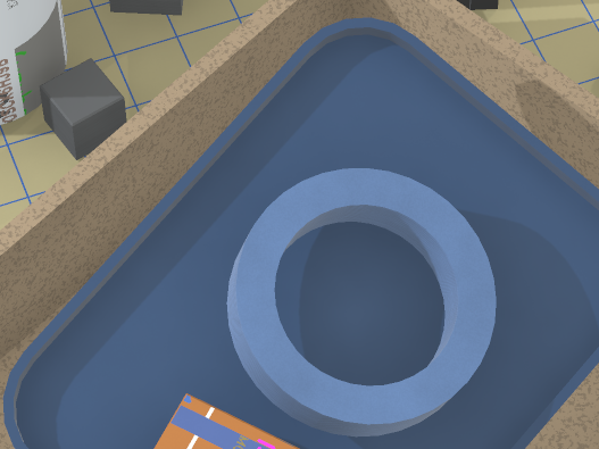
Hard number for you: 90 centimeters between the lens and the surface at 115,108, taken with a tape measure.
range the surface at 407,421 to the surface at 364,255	6 centimeters
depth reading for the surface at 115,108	90 centimeters
